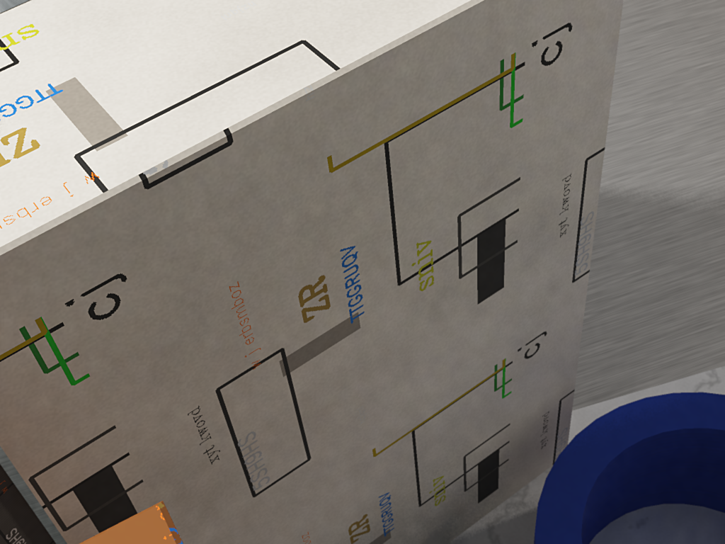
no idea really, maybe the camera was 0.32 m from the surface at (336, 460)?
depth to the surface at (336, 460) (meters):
0.26
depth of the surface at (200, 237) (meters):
0.18
